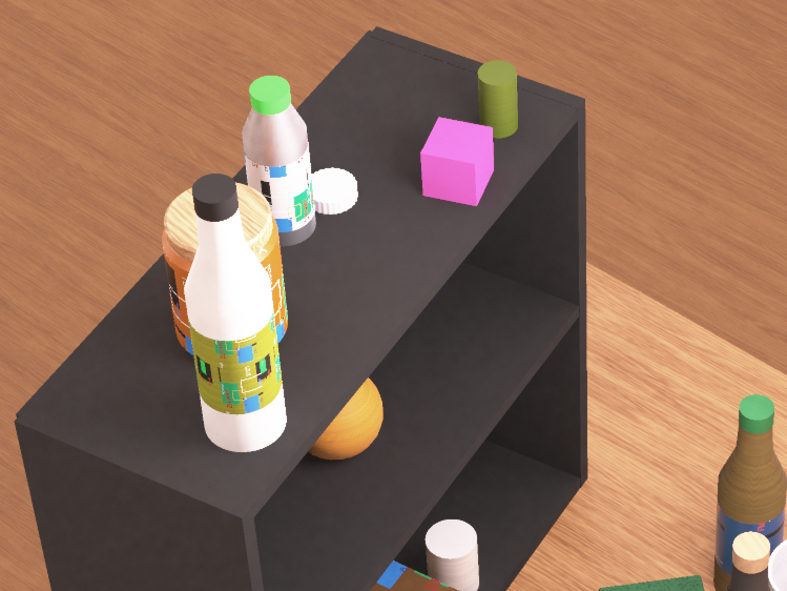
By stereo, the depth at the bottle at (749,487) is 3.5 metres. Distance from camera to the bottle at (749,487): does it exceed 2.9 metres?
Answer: yes
